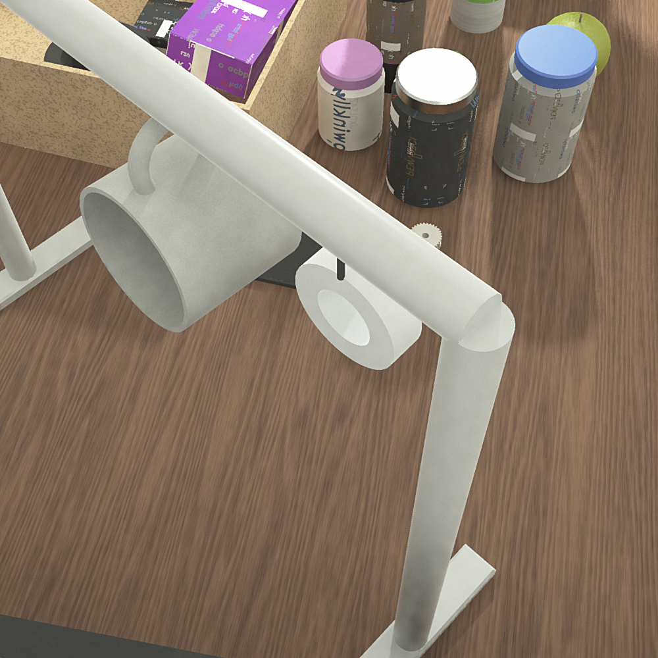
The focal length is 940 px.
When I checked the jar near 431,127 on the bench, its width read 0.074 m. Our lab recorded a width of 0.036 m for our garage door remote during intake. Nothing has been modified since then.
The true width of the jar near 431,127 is 0.074 m.
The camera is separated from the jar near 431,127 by 0.811 m.
